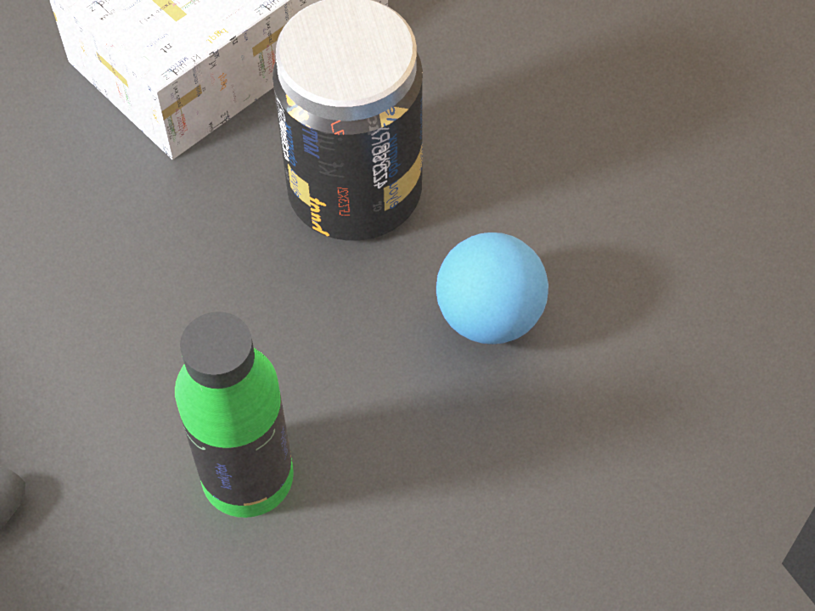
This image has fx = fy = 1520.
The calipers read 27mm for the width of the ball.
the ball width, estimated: 27mm
